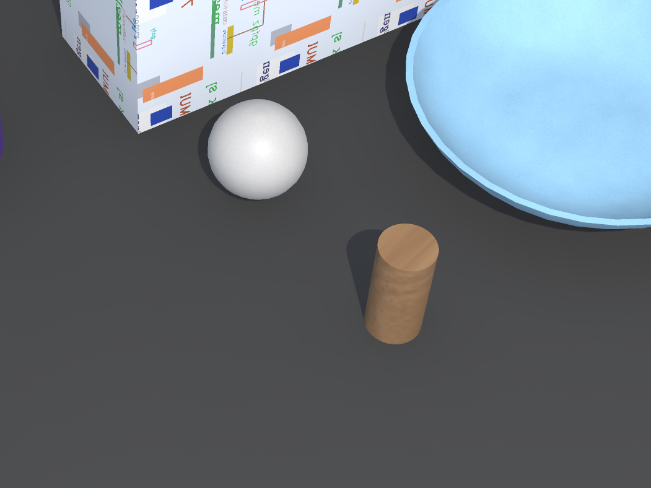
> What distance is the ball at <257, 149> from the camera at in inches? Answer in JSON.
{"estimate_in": 21.7}
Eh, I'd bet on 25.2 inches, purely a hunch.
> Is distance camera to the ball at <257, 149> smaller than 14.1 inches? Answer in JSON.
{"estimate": false}
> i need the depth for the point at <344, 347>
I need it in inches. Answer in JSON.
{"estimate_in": 21.2}
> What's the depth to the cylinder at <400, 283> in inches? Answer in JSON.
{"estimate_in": 20.2}
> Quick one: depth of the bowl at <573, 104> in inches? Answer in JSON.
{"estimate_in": 24.6}
